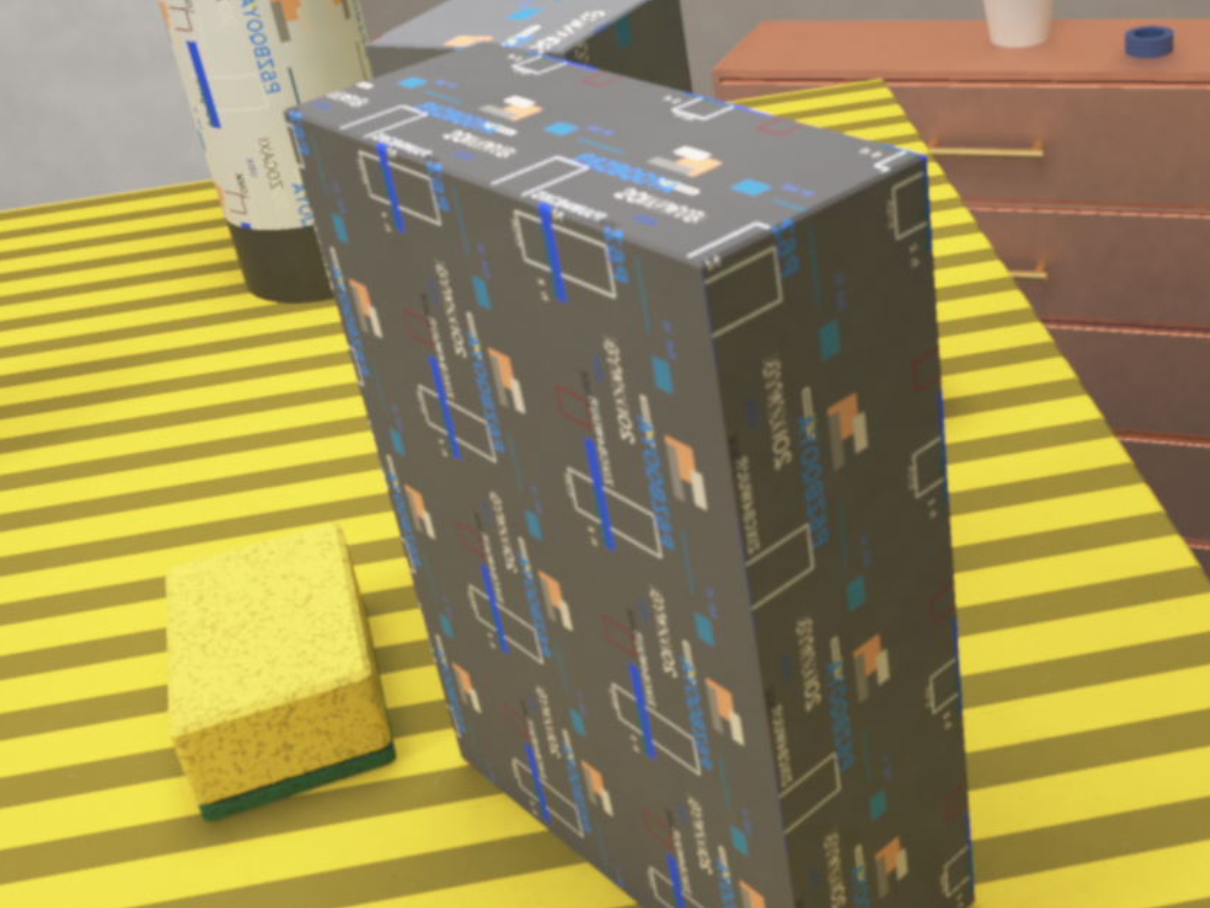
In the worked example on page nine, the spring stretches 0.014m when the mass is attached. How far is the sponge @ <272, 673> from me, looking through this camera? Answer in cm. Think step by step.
Physical size ≈ 5.8 cm
Edges: (169, 700), (372, 644)
Size in pixels = sqrt((372 - 169)^2 + (700 - 644)^2) = 211 px
Focal length ≈ 1540 px
Distance from the camera = focal length * physical size / size in pixels = 1540 * 5.8 / 211 = 42.3 cm
